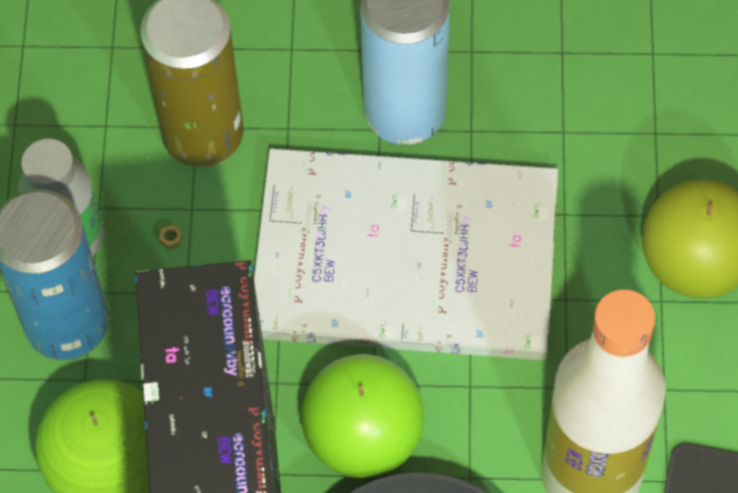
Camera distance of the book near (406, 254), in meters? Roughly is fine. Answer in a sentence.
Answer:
The distance from the camera to the book near (406, 254) is 1.4m.
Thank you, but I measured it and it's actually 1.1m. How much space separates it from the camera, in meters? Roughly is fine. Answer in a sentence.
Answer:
The book near (406, 254) is at a depth of 1.1m.
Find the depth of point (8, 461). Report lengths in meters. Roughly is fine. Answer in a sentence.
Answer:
In camera coordinates, point (8, 461) has a depth of 1.1m.
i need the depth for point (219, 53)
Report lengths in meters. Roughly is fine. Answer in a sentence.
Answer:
Point (219, 53) is at a depth of 1m.
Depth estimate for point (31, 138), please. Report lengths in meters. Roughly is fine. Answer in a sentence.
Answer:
Measured from the camera, point (31, 138) is 1.1m away.
